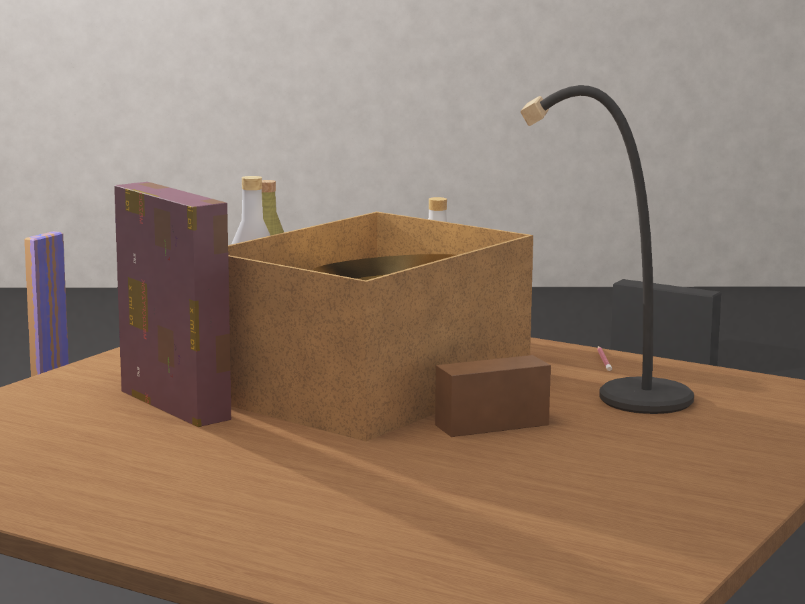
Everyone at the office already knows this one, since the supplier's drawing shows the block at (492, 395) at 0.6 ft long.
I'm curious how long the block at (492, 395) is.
0.6 ft, going by the figure you gave.
